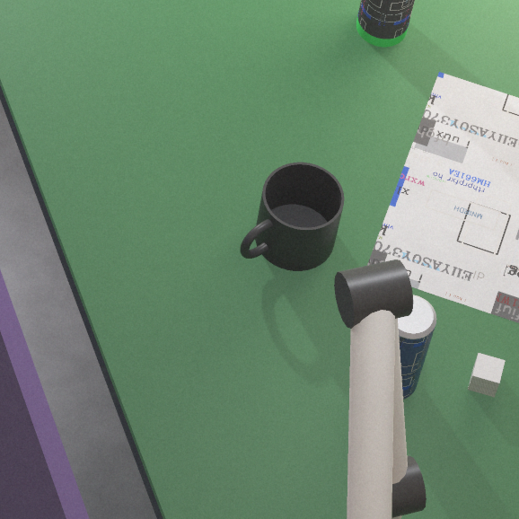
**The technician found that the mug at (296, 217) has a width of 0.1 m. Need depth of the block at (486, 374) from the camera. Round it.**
2.9 m from the camera.

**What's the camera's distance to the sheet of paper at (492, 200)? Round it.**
3.1 m.

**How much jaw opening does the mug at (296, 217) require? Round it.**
That's given as 0.1 m.

